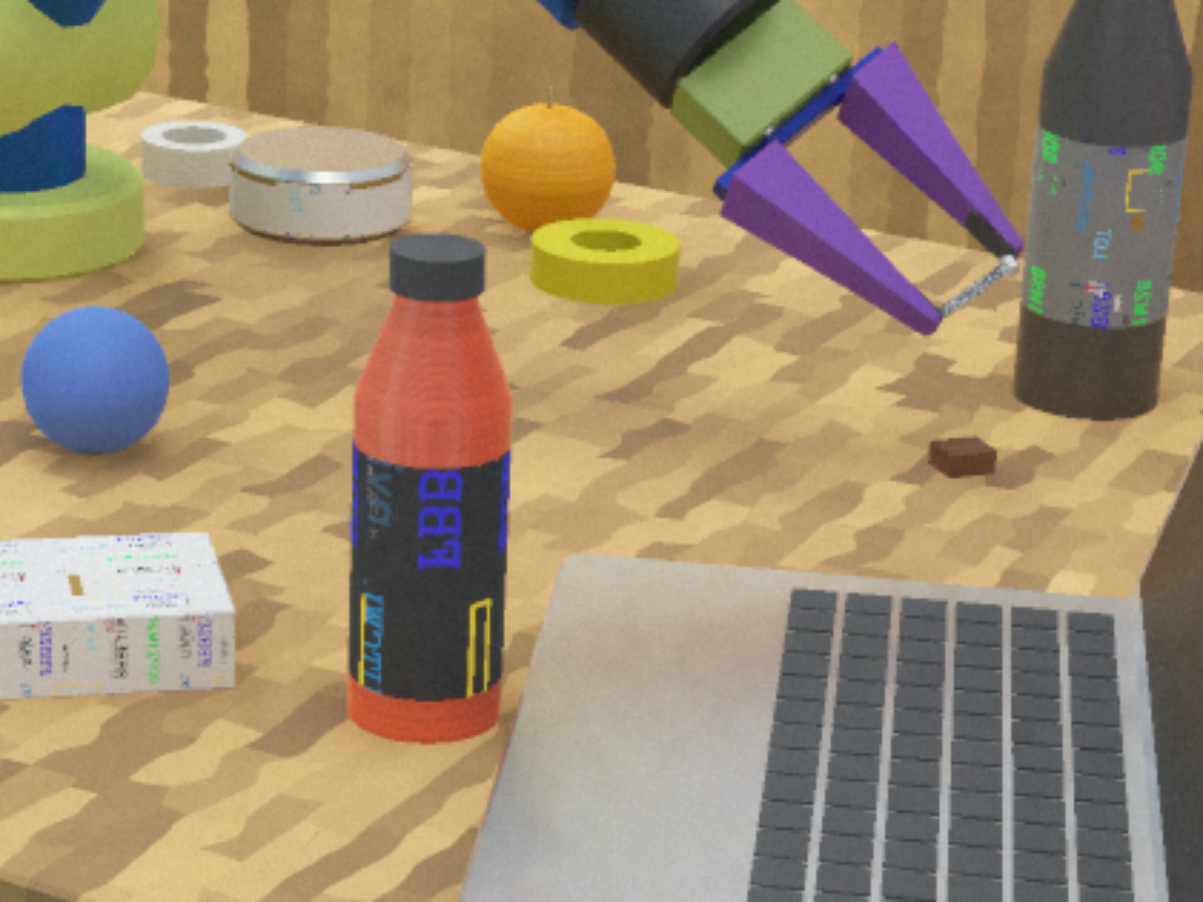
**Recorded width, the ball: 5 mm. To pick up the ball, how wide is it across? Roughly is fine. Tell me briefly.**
It looks closer to 5 cm, so I'd double-check that 5 mm.

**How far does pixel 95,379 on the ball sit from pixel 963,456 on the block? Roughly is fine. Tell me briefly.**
I get 34 cm.

